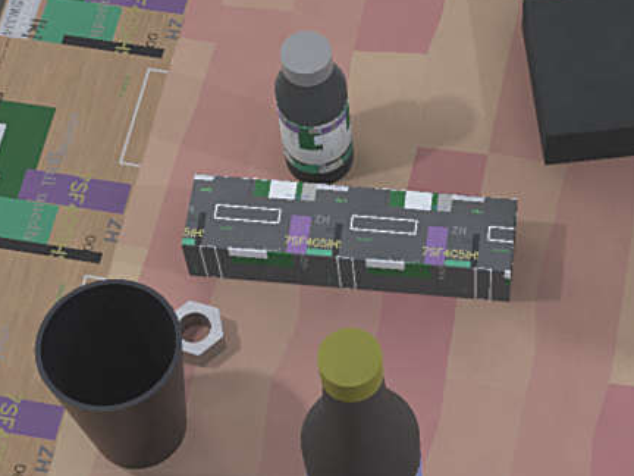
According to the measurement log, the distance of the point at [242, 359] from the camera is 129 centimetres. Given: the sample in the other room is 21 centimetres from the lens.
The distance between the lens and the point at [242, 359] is 129 centimetres.
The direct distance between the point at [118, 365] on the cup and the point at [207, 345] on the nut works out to 6 centimetres.
